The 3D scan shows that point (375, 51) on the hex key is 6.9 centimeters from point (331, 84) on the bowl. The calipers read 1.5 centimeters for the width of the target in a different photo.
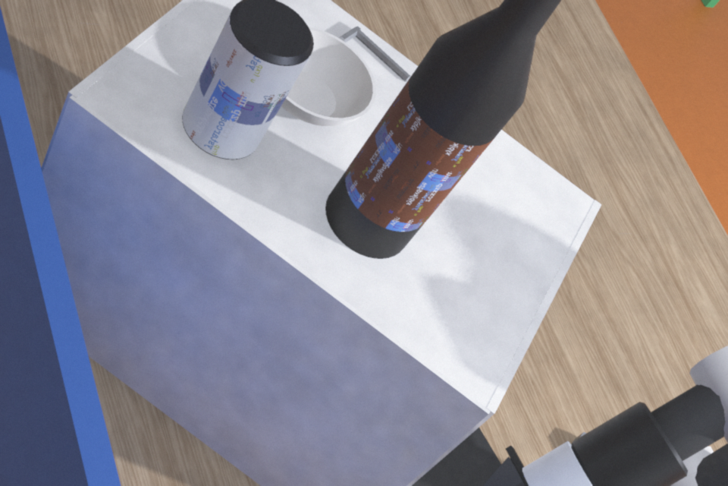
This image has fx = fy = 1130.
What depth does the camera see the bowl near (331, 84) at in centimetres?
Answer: 89.4 cm.
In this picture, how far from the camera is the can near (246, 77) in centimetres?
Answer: 74.1 cm.
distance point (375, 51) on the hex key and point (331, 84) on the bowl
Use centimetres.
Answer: 6.9 cm.
